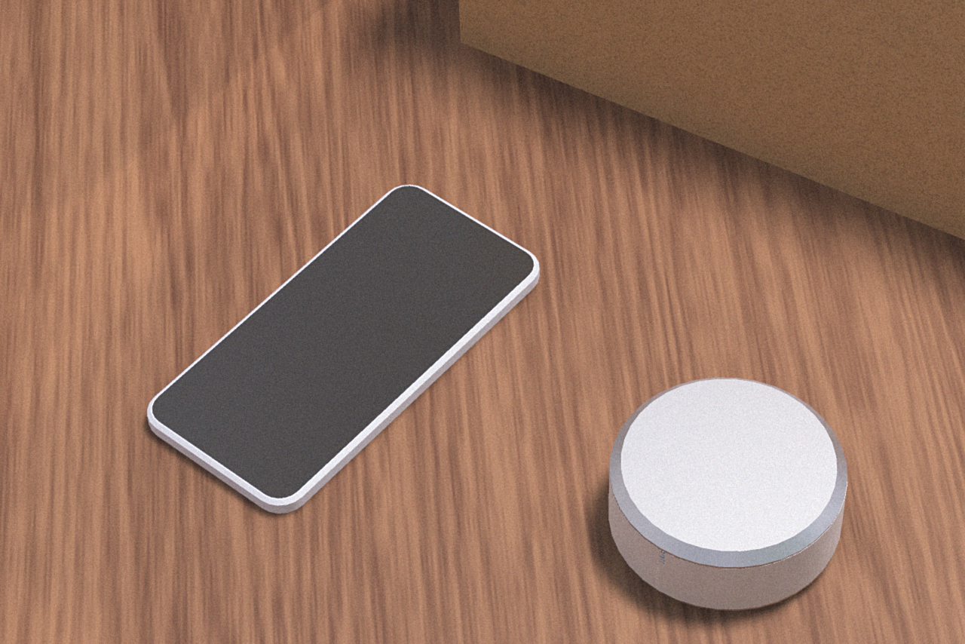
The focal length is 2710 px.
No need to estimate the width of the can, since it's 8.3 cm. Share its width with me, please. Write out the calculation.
Actual span = 8.3 cm (as stated)
No estimate is needed, so the answer is 8.3 cm.
